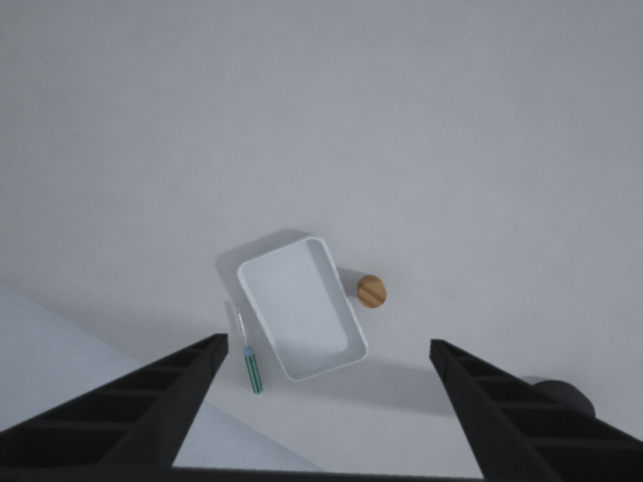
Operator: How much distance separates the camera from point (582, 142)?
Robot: about 33.3 cm
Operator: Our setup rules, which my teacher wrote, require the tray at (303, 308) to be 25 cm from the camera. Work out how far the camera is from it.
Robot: about 38.5 cm
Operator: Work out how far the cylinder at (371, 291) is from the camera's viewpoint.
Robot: about 35.6 cm
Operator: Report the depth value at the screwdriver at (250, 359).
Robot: about 39.4 cm
